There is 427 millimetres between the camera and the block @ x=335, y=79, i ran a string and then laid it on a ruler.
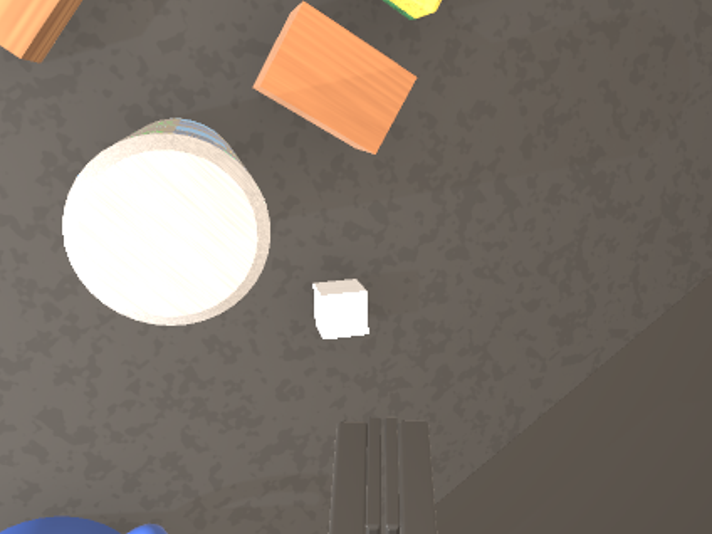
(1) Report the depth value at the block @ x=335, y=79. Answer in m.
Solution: 0.427
